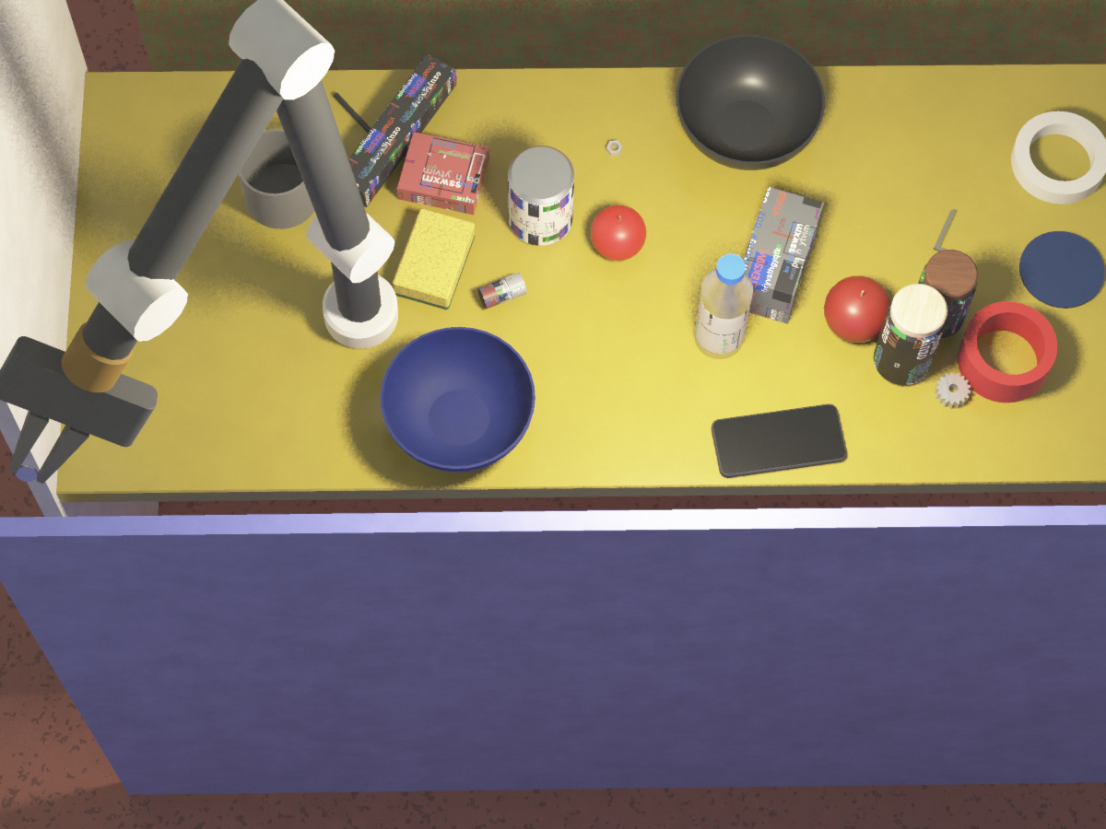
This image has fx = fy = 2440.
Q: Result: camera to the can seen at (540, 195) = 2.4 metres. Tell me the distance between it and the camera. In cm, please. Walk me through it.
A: Distance = 240.0 cm, as given
No estimate is needed, so the answer is 240.0 cm.
